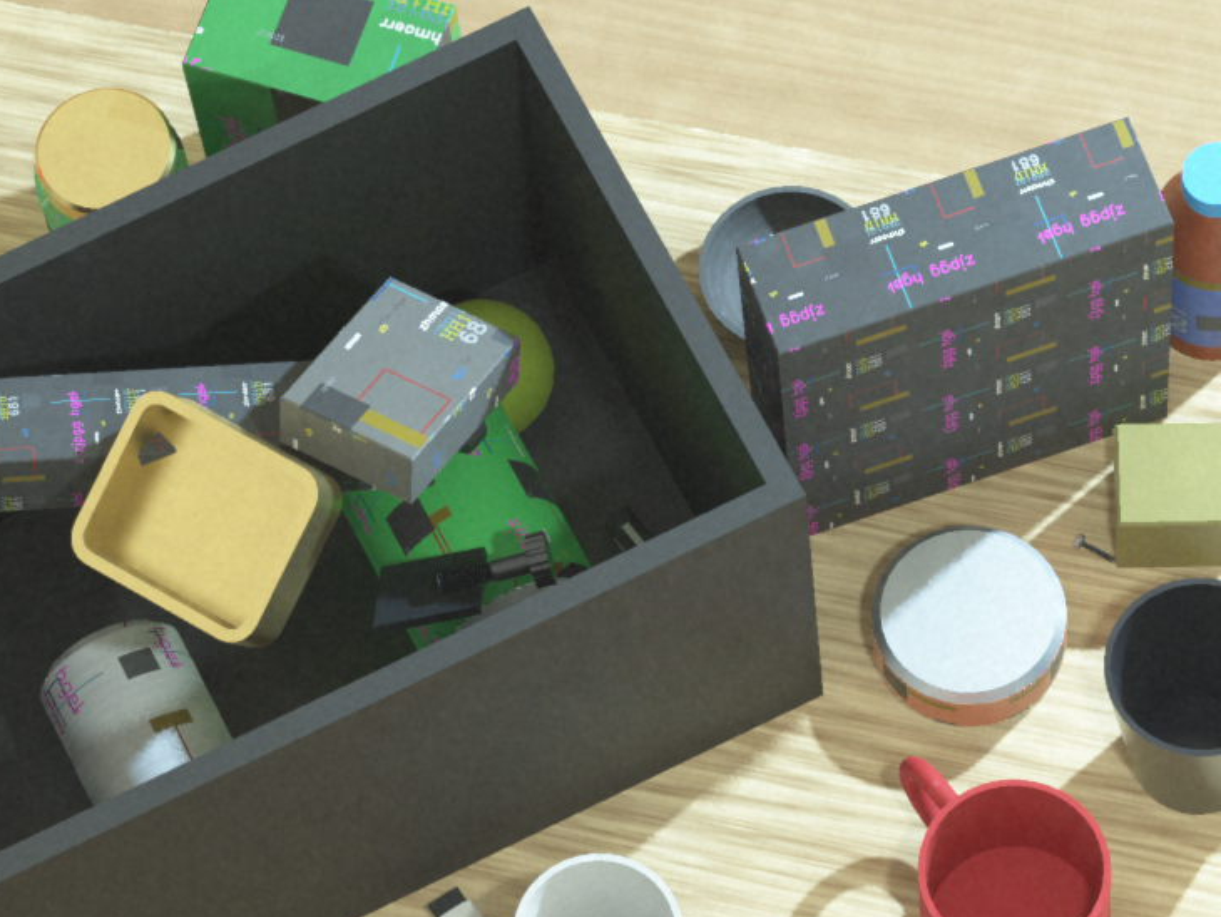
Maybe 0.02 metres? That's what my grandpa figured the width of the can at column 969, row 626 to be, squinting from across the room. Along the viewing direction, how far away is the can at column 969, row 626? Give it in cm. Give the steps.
Physical size ≈ 8.4 cm
Edges: (872, 625), (1066, 625)
Size in pixels = 1066 − 872 = 194 px
Focal length ≈ 6650 px
Depth = focal length × physical size ÷ size in pixels = 6650 × 8.4 ÷ 194 = 287.9 cm
